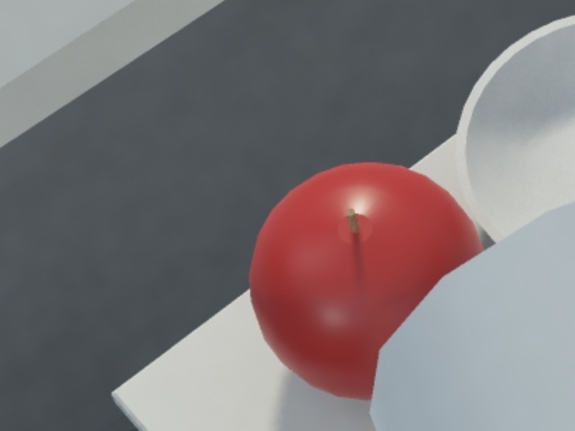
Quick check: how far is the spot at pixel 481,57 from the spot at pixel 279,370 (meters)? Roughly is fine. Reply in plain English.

The distance is about 0.33 meters.

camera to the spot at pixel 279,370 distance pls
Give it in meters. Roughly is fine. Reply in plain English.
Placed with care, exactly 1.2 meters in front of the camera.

The depth is 1.2 meters.

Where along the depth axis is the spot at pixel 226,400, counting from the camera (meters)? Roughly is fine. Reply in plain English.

1.2 meters from the camera.

